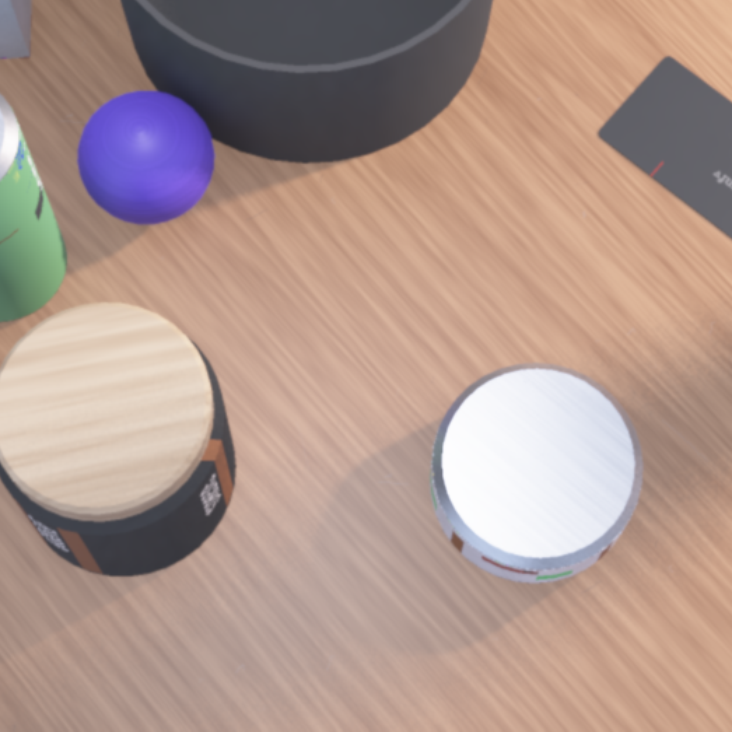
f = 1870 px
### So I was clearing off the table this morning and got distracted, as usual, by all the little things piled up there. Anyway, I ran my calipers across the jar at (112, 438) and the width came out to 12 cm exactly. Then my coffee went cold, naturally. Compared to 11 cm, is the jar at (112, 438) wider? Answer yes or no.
Yes.

